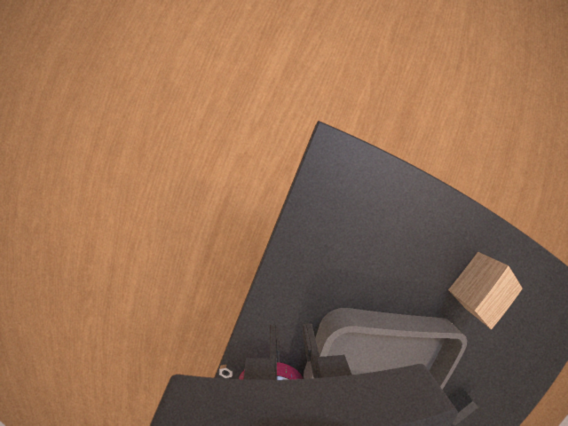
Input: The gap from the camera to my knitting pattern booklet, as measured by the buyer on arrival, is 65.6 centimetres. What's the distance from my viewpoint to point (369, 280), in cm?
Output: 28.4 centimetres
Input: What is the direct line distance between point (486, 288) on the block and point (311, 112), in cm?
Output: 87.5 centimetres
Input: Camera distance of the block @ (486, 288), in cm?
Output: 23.1 centimetres
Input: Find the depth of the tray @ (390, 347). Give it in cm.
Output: 29.4 centimetres
